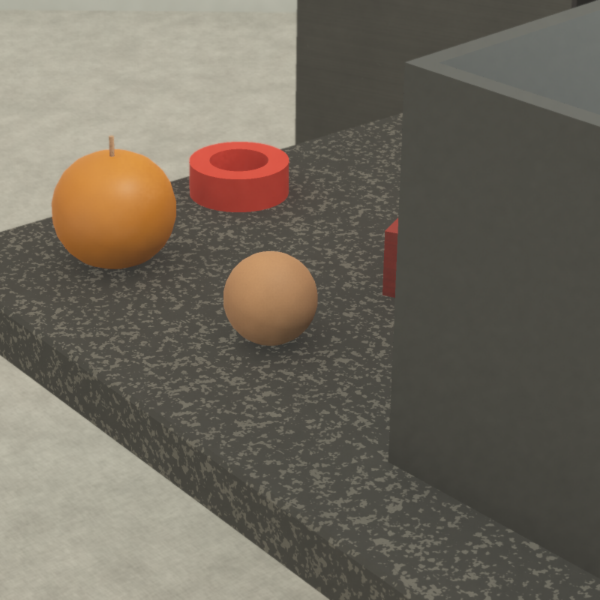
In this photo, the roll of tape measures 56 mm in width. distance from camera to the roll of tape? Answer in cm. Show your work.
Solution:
Physical span ≈ 5.6 cm, as given
Edge pixels: (190, 177), (288, 177)
Span in pixels = 288 - 190 = 98 px
Focal length ≈ 1800 px
Depth = focal length × physical span / span in pixels = 1800 × 5.6 / 98 = 102.9 cm
